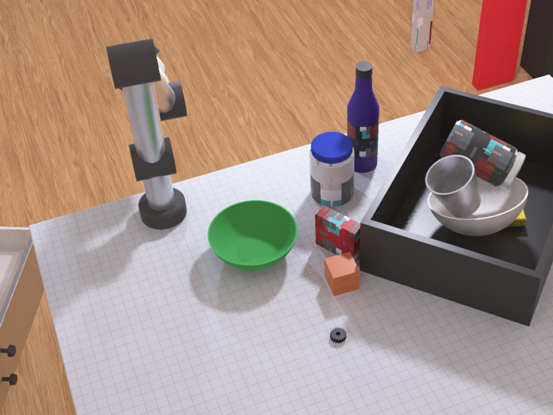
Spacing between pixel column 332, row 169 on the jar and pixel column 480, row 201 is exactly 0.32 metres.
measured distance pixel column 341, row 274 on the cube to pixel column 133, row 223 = 0.51 metres.
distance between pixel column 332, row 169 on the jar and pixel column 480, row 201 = 0.32 metres.
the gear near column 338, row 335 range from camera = 1.73 metres.
